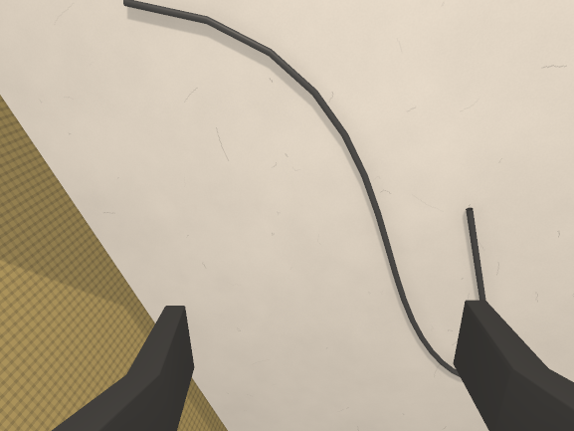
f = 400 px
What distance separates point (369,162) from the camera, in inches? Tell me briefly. In camera coordinates, point (369,162) has a depth of 8.1 inches.
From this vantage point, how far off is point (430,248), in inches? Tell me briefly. The depth of point (430,248) is 8.8 inches.
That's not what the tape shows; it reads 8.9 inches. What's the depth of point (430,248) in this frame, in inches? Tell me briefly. The camera depth at point (430,248) is 8.9 inches.
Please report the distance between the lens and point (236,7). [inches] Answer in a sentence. Seen from the camera, point (236,7) lies at a depth of 7.3 inches.
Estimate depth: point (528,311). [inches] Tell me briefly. In camera coordinates, point (528,311) has a depth of 9.2 inches.
